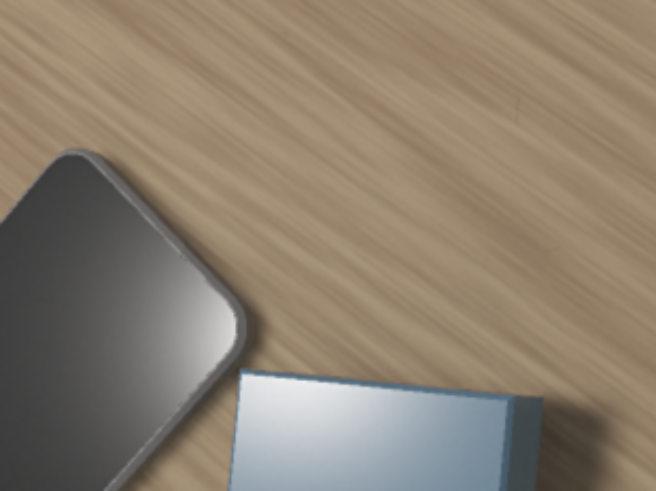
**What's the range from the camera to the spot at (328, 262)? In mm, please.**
255

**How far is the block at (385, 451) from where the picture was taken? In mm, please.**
203

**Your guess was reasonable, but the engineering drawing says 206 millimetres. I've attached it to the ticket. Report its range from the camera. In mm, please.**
206

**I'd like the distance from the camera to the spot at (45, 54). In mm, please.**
296

